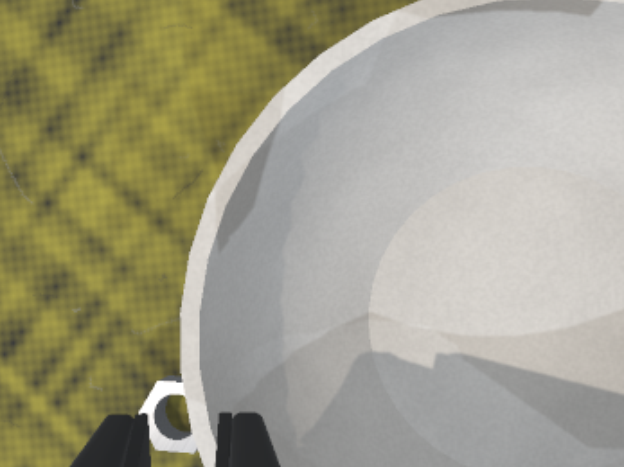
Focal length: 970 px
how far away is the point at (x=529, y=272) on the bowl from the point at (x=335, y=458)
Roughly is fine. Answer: Approximately 5 centimeters.
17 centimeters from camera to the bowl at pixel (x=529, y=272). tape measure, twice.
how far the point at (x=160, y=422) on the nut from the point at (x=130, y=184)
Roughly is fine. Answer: Straight line: 5 centimeters.
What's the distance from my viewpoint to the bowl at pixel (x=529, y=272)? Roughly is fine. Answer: The depth is 17 centimeters.
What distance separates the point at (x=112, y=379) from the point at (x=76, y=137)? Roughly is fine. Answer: I get 5 centimeters.
